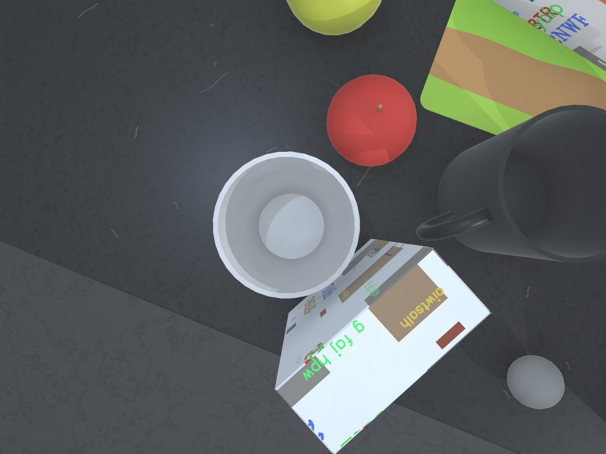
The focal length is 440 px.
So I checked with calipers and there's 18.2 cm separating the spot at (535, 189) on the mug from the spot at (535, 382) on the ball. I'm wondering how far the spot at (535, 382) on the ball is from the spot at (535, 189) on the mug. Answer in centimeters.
18.2
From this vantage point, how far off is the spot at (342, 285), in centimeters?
34.1
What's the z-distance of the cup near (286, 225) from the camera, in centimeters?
43.6
